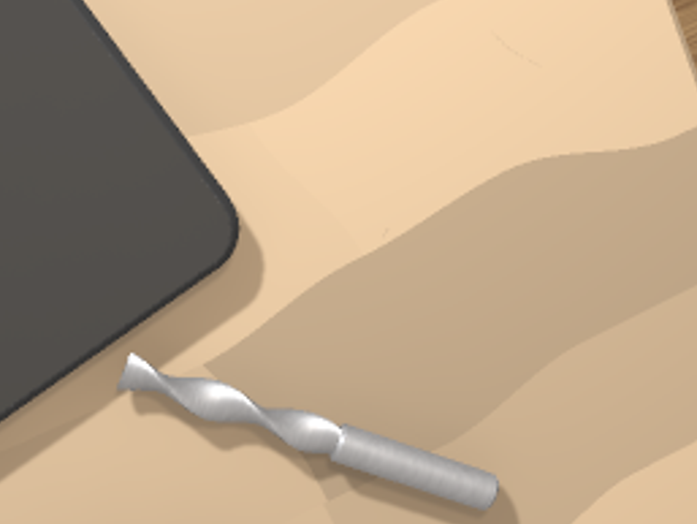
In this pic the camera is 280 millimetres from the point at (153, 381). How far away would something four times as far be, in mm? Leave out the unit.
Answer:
1120
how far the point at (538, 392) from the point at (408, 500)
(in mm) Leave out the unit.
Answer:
42
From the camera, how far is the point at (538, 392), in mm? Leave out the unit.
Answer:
302
